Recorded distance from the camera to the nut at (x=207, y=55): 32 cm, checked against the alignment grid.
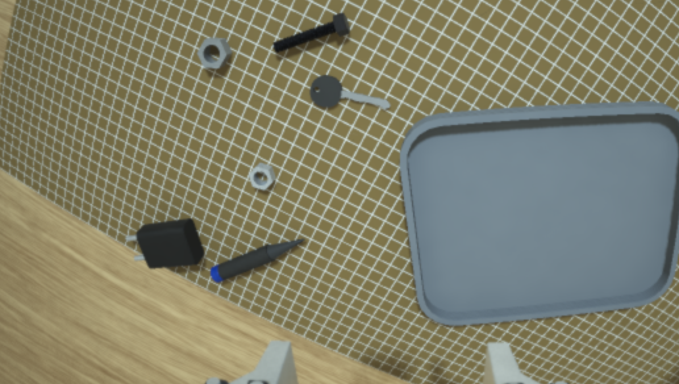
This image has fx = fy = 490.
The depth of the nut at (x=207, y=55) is 32 cm.
